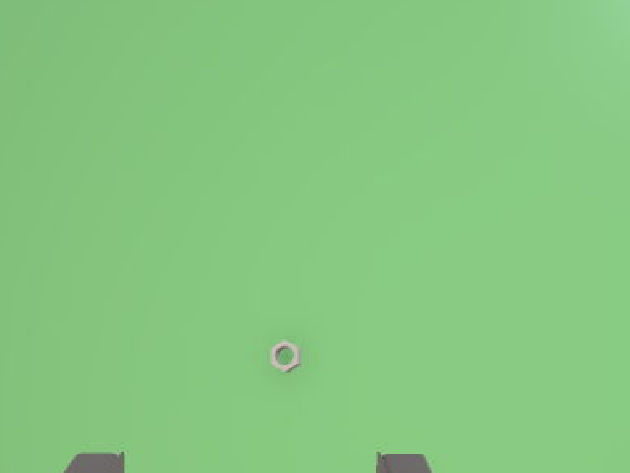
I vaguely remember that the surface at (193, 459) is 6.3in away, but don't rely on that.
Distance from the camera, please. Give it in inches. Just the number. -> 8.7
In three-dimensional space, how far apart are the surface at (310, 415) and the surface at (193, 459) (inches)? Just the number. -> 1.7
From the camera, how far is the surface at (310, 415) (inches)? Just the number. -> 8.7
